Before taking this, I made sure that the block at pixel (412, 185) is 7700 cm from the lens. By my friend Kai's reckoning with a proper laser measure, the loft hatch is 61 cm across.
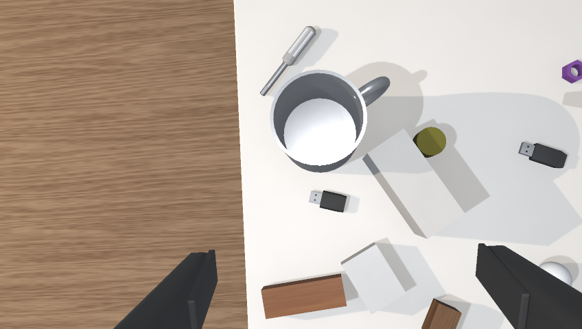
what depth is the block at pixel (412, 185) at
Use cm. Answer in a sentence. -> I think there's been a mix-up: it looks like 39.5 cm, not 7700 cm.
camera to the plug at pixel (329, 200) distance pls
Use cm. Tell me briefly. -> Depth: 45.1 cm.
